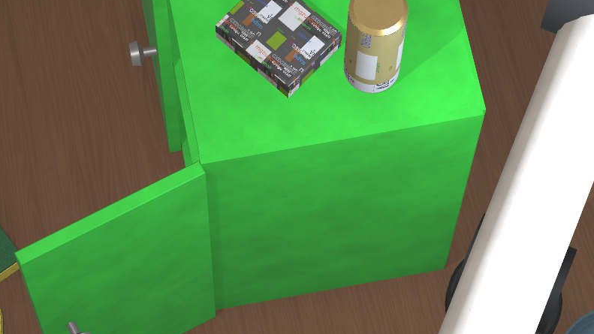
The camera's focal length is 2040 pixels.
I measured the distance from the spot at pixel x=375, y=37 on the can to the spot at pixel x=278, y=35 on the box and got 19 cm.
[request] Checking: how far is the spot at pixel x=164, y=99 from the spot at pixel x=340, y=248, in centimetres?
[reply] The distance from the spot at pixel x=164, y=99 to the spot at pixel x=340, y=248 is 35 centimetres.
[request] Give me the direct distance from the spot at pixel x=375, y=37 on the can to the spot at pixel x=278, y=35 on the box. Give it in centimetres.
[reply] A straight line from the spot at pixel x=375, y=37 on the can to the spot at pixel x=278, y=35 on the box would be 19 centimetres long.
